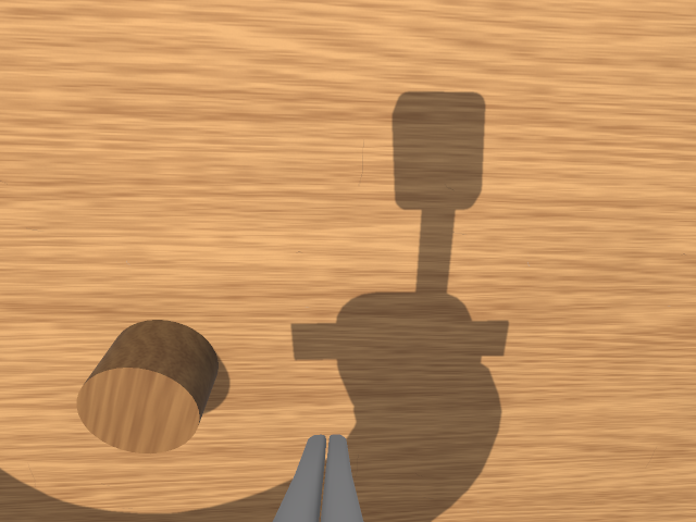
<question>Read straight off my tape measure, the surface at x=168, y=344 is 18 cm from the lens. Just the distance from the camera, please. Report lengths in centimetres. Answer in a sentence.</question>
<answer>It's 18 cm, as stated.</answer>
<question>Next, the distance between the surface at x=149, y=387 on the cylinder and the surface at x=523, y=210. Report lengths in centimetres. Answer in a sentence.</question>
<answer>I get 14.6 cm.</answer>
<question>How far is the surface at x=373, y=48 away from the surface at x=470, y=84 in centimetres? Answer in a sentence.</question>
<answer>It comes to 3.2 cm.</answer>
